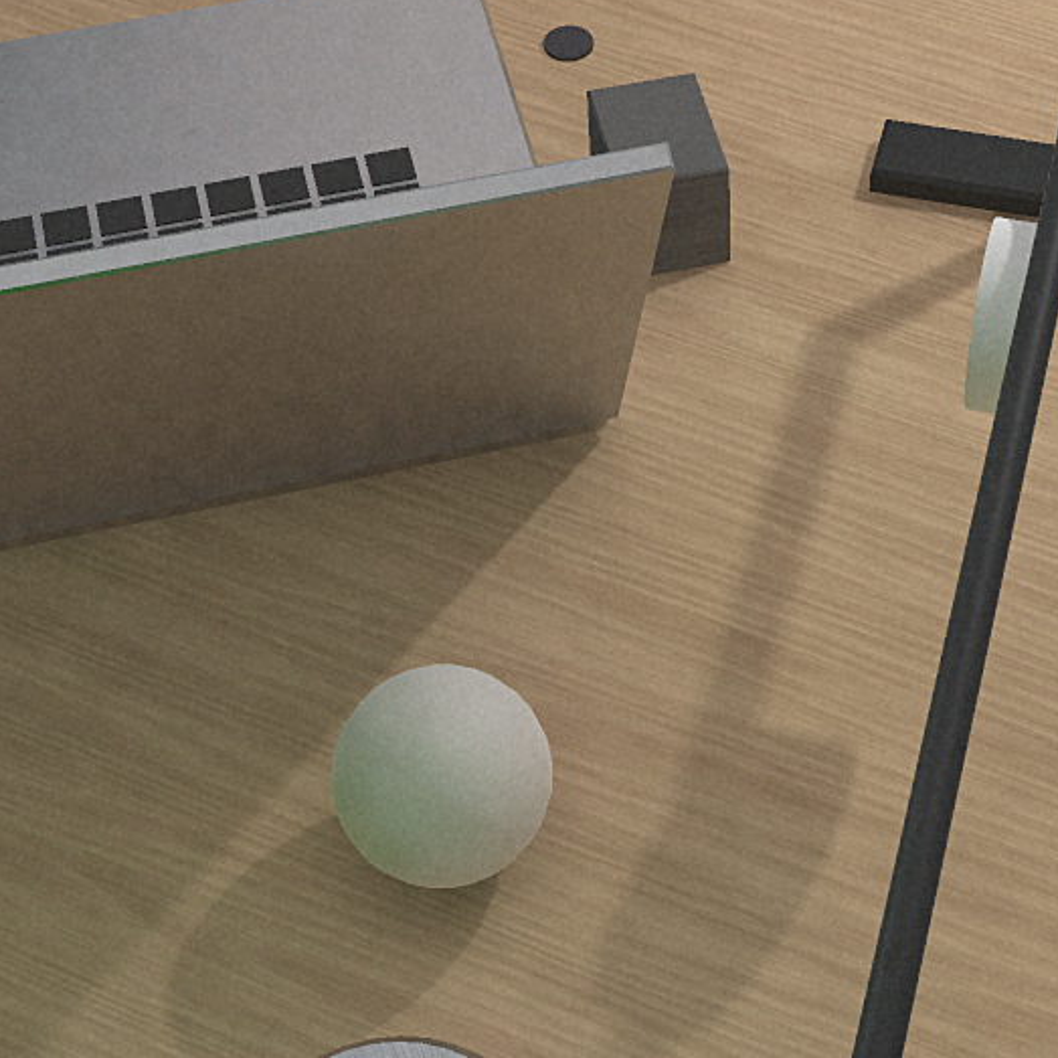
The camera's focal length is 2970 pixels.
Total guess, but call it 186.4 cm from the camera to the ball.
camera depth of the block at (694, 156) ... 100.7 cm.
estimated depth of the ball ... 82 cm.
